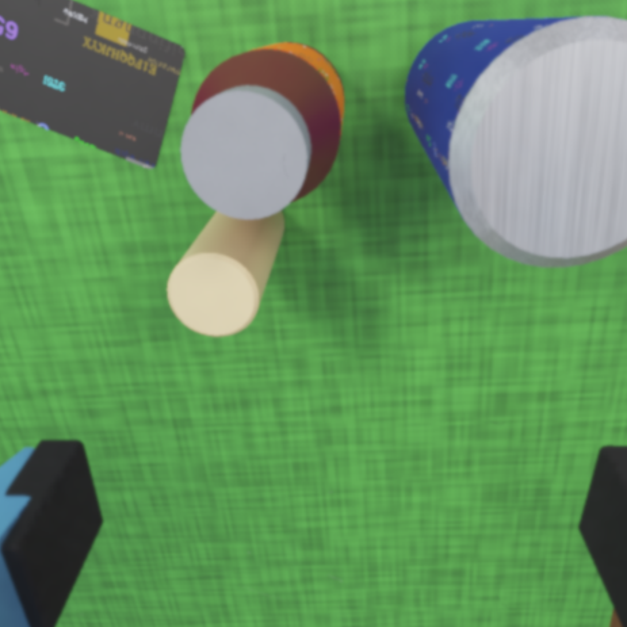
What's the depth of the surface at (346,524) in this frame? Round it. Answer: 35 centimetres
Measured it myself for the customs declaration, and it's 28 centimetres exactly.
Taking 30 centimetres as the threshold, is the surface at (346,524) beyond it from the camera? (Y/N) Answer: N
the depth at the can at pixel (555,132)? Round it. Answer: 10 centimetres
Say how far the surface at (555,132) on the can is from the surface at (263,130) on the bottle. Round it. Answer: 5 centimetres
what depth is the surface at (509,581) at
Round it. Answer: 29 centimetres
